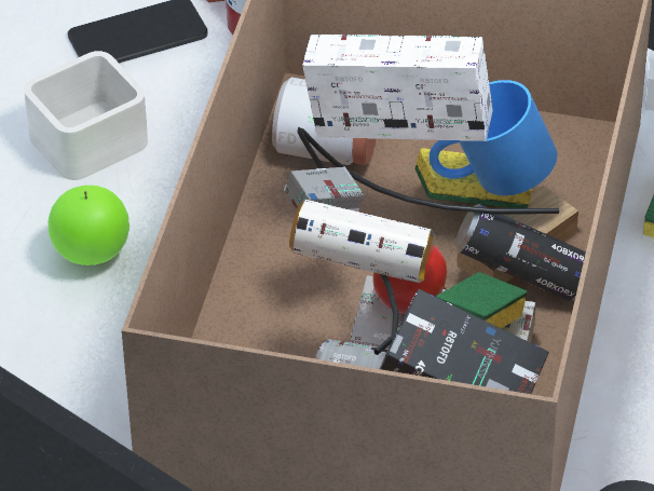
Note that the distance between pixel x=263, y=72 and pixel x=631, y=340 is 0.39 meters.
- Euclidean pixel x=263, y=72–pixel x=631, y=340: 0.39 meters.
